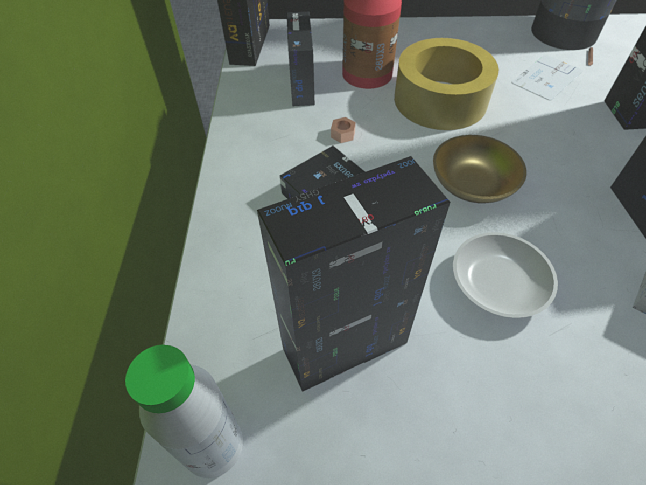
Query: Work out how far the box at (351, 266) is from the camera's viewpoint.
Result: approx. 24.6 cm
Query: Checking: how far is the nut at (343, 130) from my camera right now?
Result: approx. 51.5 cm
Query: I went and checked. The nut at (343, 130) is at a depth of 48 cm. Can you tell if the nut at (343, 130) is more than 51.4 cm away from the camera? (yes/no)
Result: no
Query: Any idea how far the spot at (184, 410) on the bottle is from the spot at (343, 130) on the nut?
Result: approx. 33.6 cm
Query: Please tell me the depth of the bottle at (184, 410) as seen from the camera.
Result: approx. 22 cm
